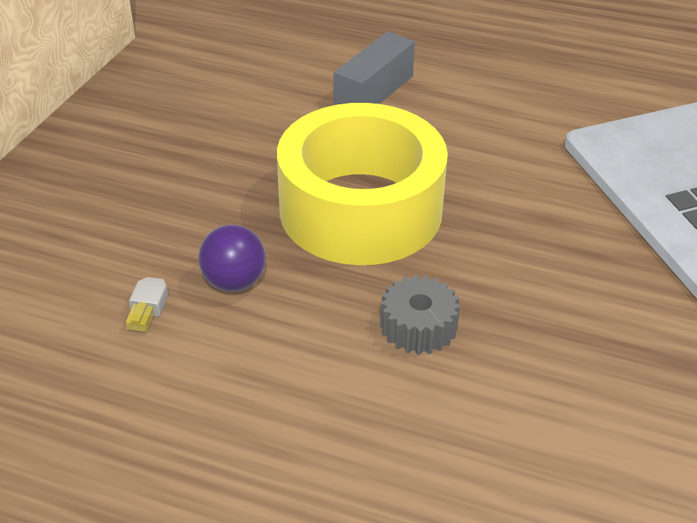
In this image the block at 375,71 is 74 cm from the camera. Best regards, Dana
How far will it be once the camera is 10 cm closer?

64 cm

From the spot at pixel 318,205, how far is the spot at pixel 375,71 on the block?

~16.8 cm

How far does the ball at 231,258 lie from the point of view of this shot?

~59.1 cm

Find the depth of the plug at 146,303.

~59.4 cm

